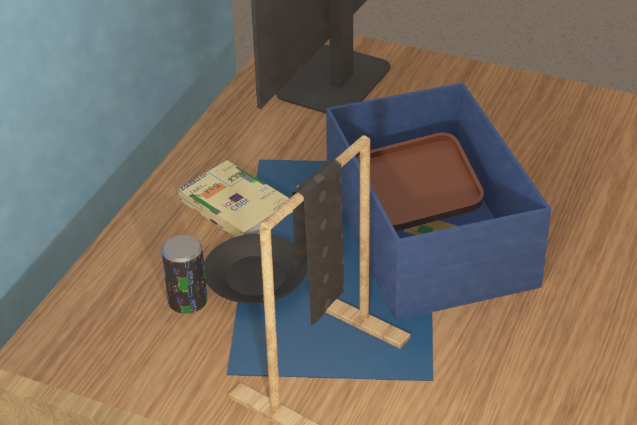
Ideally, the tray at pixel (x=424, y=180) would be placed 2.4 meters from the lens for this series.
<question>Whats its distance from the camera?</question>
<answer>2.27 meters</answer>
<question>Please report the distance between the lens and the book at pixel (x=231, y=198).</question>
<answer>2.34 meters</answer>
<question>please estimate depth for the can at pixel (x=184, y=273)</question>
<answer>2.09 meters</answer>
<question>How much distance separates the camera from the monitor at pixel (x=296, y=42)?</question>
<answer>2.45 meters</answer>
